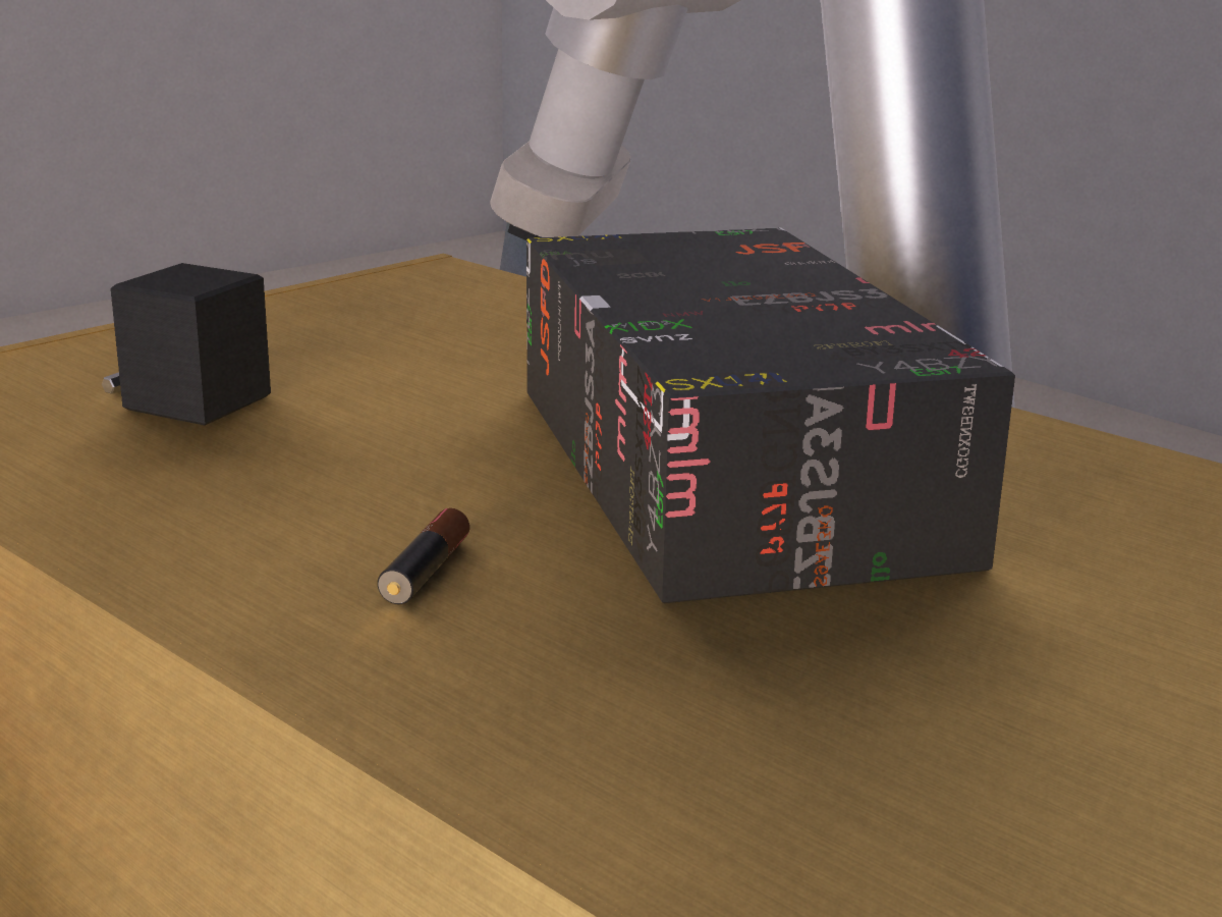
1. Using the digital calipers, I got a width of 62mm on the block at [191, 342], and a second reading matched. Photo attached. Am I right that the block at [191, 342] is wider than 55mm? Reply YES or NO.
YES
